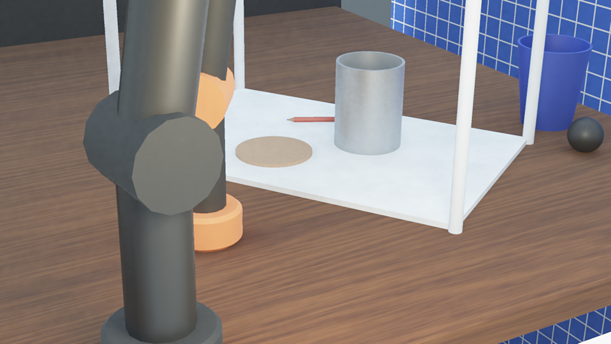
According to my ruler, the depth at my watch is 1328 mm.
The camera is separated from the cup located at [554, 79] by 1194 mm.
